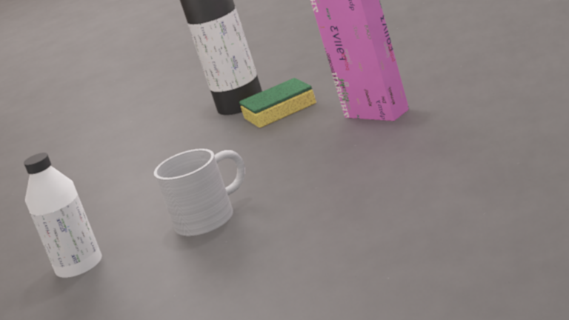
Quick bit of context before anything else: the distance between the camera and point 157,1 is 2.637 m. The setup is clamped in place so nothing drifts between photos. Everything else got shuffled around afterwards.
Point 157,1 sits 2.637 m from the camera.
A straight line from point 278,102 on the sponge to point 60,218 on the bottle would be 0.447 m long.
